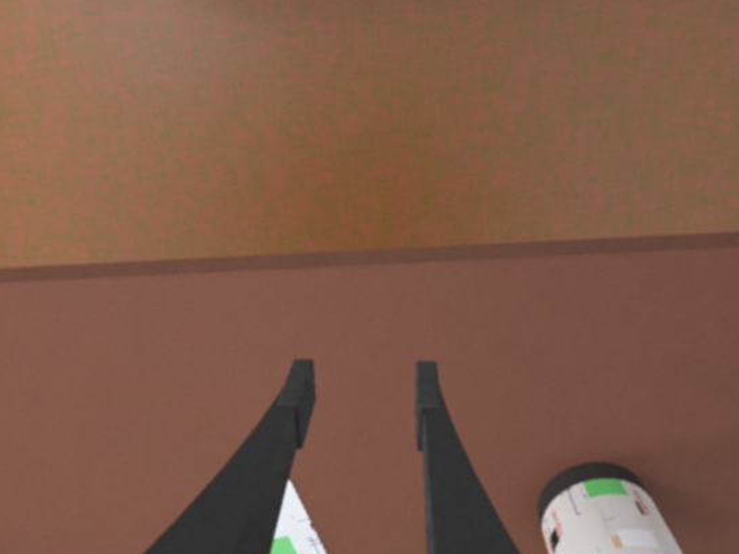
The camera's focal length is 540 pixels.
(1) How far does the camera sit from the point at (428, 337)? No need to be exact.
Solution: The distance from the camera to the point at (428, 337) is 30 cm.
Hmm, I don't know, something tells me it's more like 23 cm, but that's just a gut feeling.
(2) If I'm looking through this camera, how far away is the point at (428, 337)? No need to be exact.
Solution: The point at (428, 337) sits 30 cm from the camera.
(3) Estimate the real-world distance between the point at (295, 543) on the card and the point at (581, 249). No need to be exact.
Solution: The straight-line distance between the point at (295, 543) on the card and the point at (581, 249) is 26 cm.
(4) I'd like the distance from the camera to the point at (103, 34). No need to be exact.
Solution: The point at (103, 34) is at a depth of 94 cm.
